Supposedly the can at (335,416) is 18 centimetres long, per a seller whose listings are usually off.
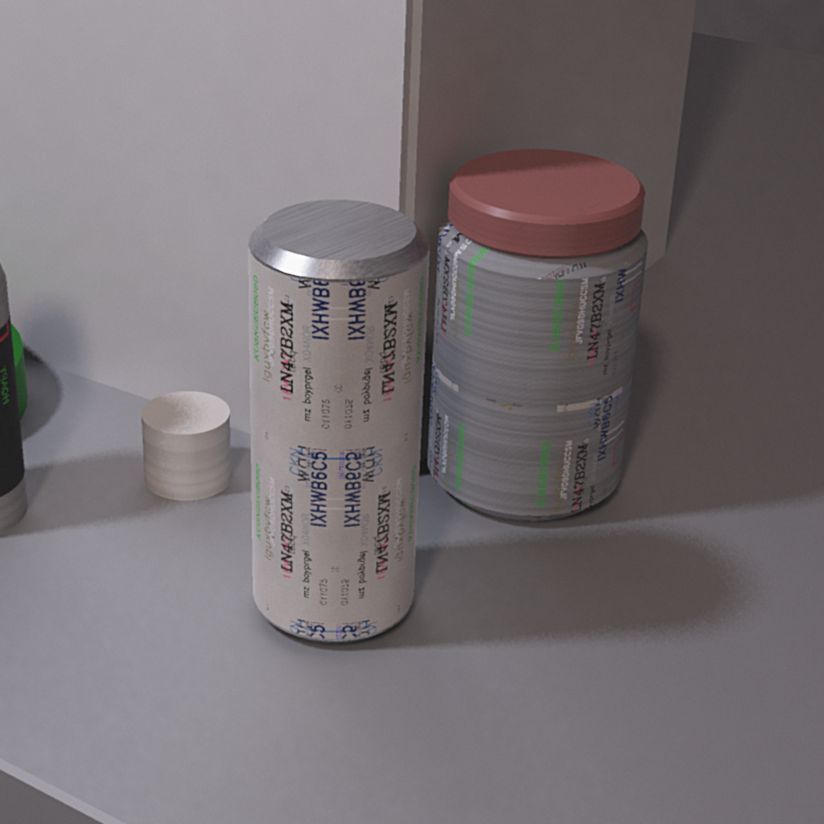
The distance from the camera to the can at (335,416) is 48.8 centimetres.
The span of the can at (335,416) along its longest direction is 13.9 centimetres.
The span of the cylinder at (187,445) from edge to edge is 3.2 centimetres.
